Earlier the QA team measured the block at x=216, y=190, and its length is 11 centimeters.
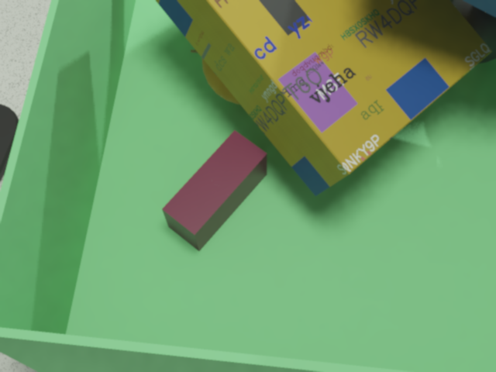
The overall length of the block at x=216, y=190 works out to 11 centimeters.
